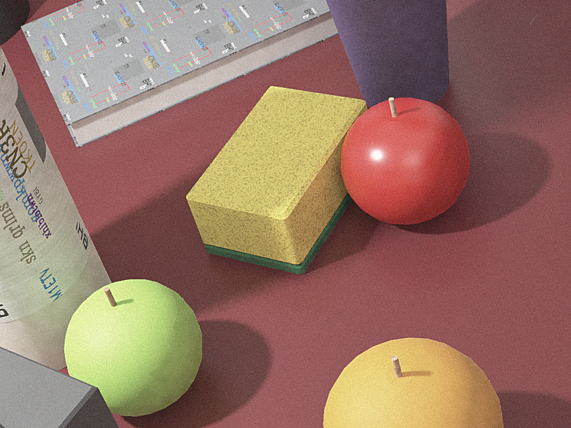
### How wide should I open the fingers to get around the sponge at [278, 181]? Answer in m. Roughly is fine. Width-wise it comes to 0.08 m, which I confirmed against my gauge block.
0.08 m

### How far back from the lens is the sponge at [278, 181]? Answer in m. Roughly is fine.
0.7 m

